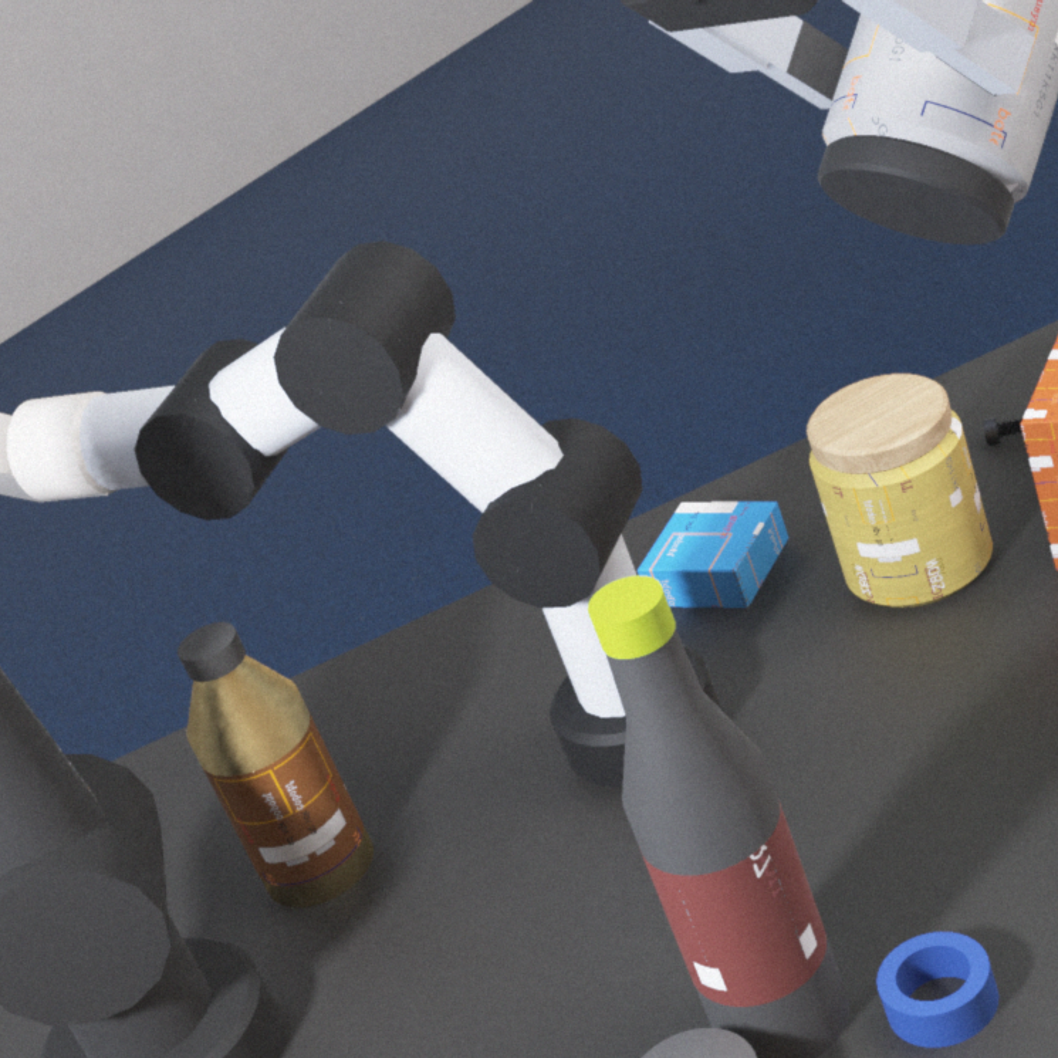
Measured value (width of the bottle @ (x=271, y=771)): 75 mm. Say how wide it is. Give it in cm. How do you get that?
Actual span = 7.5 cm, as given
No estimate is needed, so the answer is 7.5 cm.
